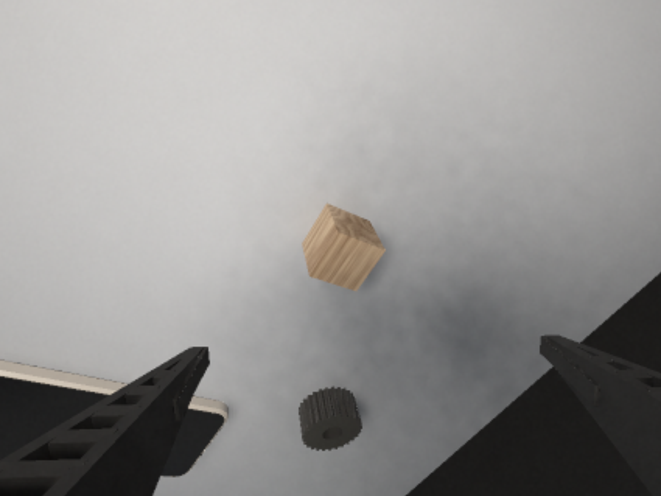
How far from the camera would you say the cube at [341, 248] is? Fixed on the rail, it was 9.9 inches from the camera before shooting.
That's given as 9.9 inches.

